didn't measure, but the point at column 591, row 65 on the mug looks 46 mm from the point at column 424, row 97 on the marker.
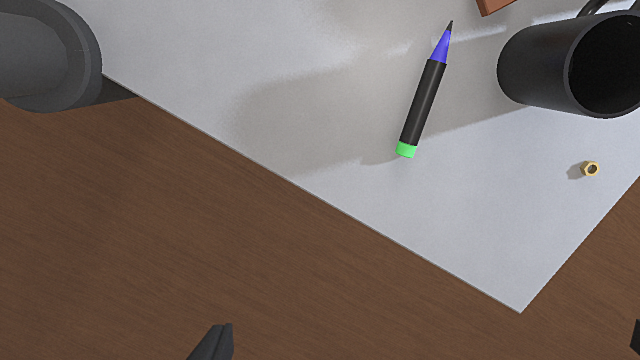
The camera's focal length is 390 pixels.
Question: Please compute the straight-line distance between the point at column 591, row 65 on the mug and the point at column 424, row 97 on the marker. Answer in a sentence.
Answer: Between the point at column 591, row 65 on the mug and the point at column 424, row 97 on the marker, the distance is 130 mm.

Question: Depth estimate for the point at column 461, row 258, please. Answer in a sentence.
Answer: Along the camera's viewing axis, the point at column 461, row 258 is 384 mm out.

